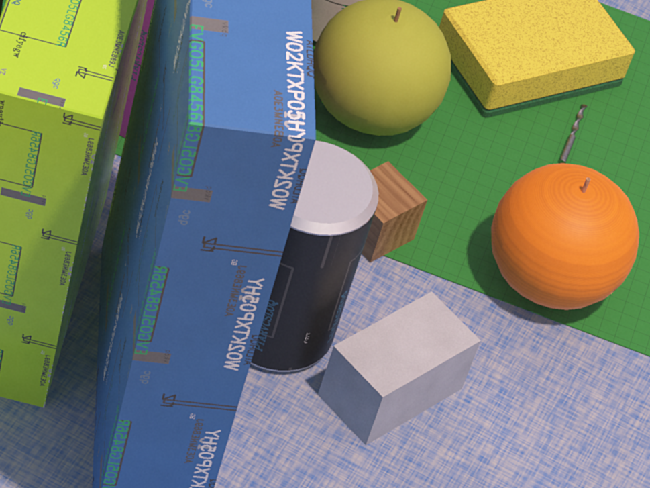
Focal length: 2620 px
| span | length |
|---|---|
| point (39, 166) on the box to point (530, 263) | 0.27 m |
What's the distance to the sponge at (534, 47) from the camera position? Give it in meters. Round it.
It's 1.31 m away.
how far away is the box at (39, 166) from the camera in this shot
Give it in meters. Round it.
That's 1.03 m.
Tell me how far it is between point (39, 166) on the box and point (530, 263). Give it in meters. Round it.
0.27 m
